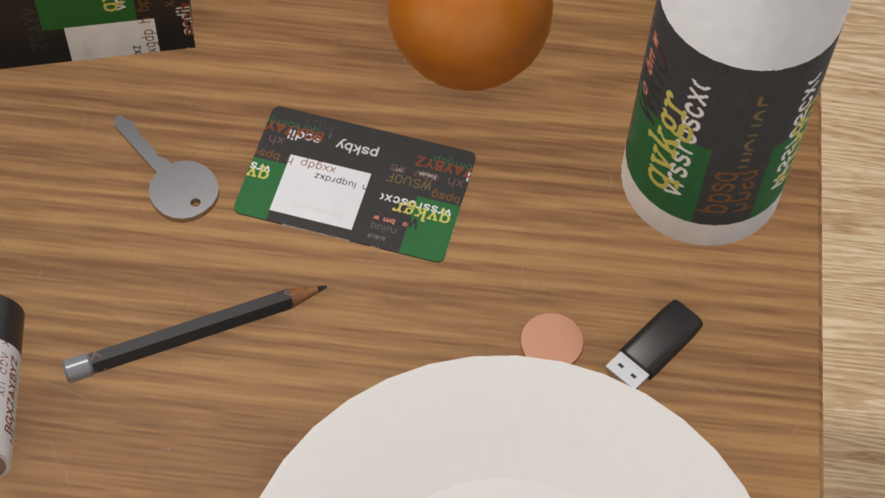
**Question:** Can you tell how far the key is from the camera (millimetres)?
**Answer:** approx. 663 mm

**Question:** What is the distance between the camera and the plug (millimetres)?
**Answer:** approx. 625 mm

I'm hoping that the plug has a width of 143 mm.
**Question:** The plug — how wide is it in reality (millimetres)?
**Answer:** approx. 16 mm

